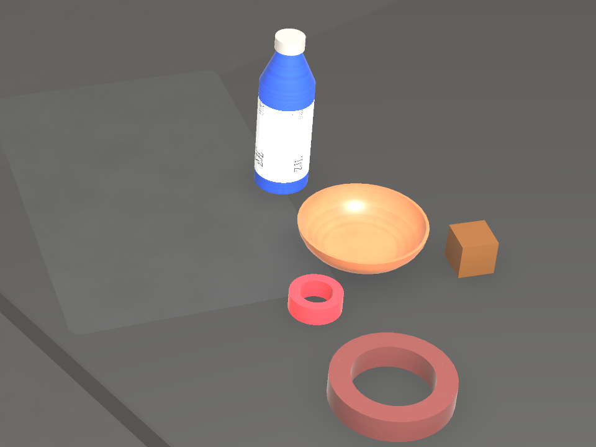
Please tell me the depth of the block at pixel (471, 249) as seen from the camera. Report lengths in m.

1.51 m

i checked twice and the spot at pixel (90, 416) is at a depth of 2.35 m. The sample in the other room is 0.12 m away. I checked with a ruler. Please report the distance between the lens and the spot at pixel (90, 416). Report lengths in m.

2.35 m

